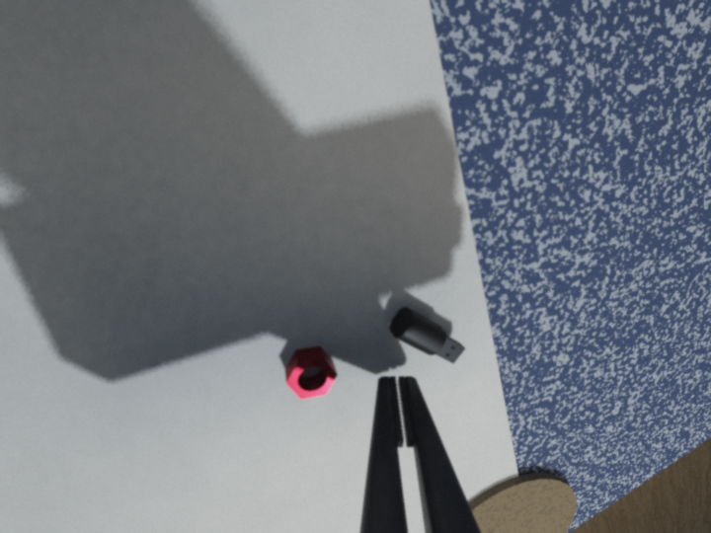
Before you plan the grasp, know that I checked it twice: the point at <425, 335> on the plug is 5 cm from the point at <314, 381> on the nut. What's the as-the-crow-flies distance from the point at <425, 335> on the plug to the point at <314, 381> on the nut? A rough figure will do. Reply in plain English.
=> It comes to 5 cm.
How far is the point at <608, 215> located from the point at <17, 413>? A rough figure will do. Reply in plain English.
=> I get 25 cm.
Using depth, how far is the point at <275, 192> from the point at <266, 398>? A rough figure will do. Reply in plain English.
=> I get 9 cm.
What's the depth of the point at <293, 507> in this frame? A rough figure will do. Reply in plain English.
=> That's 17 cm.
